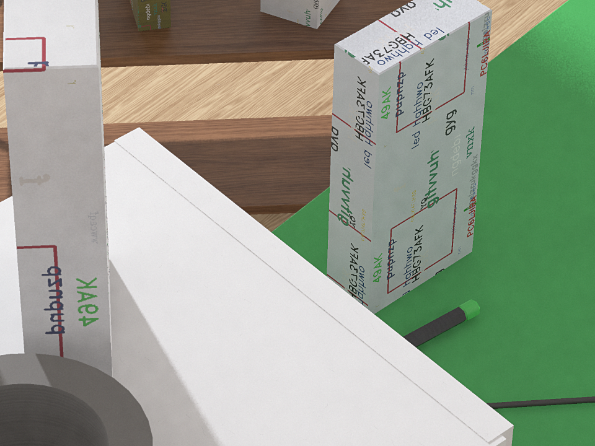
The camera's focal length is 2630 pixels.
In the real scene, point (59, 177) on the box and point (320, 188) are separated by 189.5 cm, point to point.
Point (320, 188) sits 298.8 cm from the camera.
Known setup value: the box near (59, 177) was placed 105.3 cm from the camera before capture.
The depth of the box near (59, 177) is 105.3 cm.
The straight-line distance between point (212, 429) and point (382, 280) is 39.9 cm.
